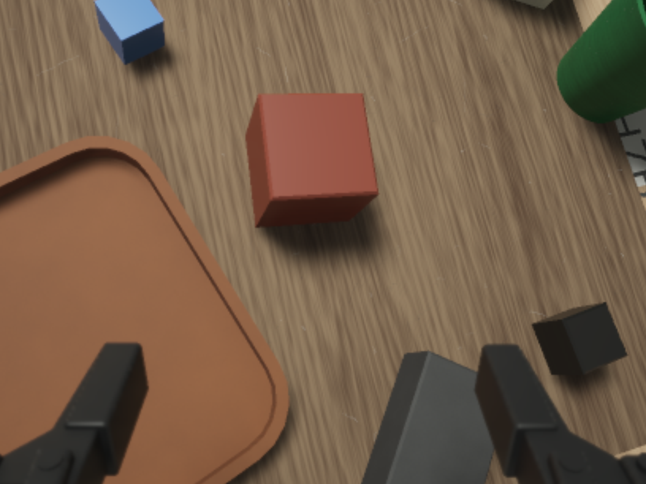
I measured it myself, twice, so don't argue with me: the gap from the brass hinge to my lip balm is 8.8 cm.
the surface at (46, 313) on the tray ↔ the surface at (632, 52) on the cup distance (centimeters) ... 30
